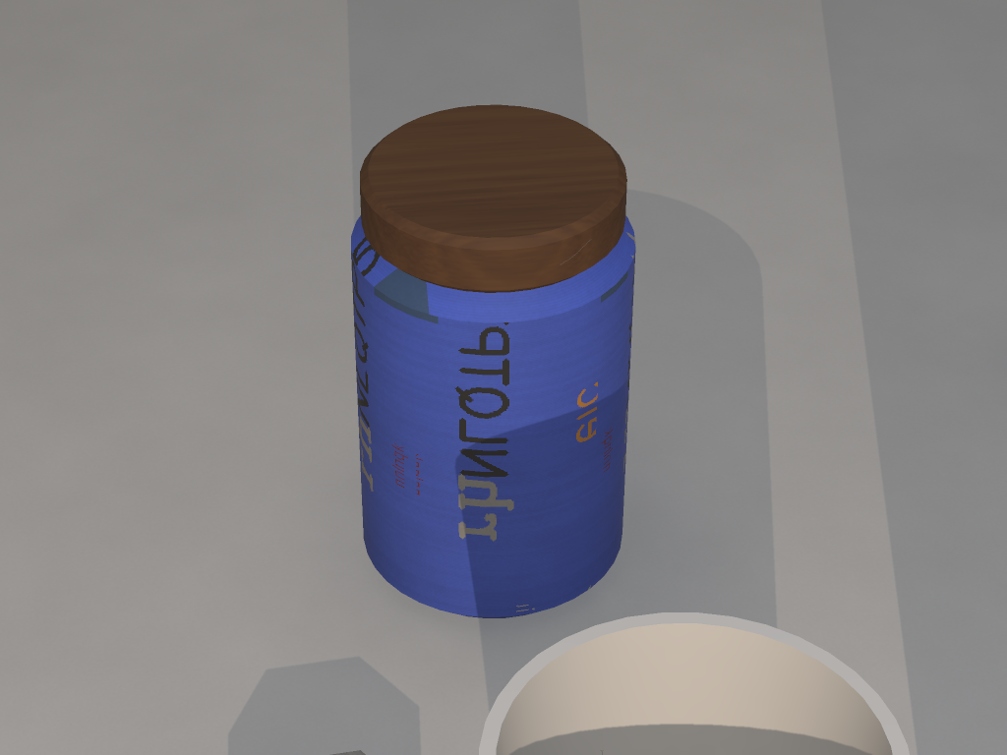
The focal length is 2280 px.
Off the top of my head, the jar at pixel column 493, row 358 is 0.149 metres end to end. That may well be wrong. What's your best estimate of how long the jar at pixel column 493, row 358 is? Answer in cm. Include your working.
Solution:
Distance ≈ 56.1 cm
Edge pixels: (493, 105), (493, 617)
Apparent span = 617 - 105 = 512 px
Real span = distance × apparent span / focal length = 56.1 × 512 / 2280 = 12.6 cm
